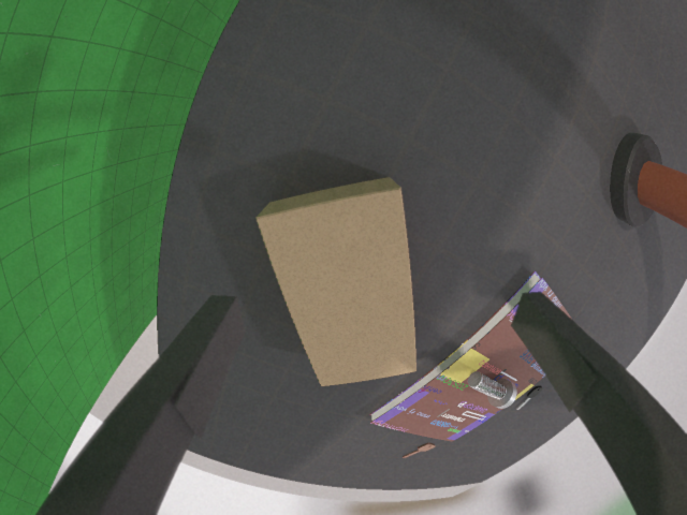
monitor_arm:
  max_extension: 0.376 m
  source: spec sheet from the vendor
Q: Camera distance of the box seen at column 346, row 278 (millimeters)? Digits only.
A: 145
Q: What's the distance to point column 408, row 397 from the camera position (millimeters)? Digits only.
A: 231
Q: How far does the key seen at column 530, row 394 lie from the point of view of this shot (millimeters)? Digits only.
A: 266
